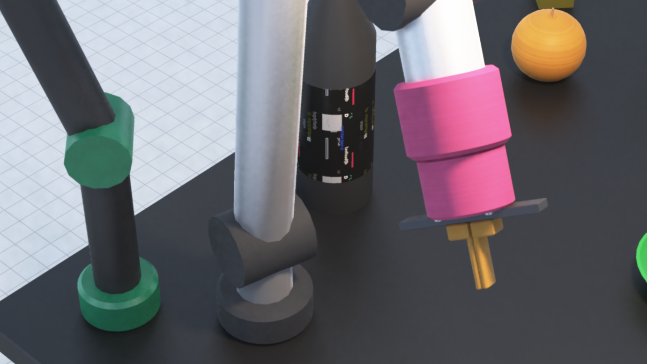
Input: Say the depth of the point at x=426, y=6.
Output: 86.9 centimeters
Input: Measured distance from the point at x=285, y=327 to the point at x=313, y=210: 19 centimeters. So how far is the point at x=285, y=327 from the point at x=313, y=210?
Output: 19 centimeters
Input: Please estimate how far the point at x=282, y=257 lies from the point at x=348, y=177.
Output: 18.9 centimeters
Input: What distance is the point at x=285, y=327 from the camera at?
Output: 129.7 centimeters
